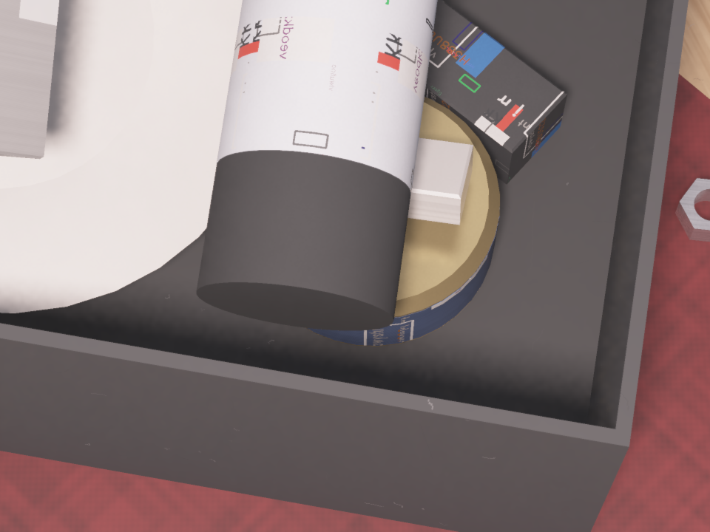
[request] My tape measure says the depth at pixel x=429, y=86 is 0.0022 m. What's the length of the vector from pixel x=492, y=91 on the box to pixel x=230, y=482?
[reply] roughly 0.161 m
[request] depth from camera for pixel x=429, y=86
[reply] It looks closer to 0.662 m, so I'd double-check that 0.0022 m.
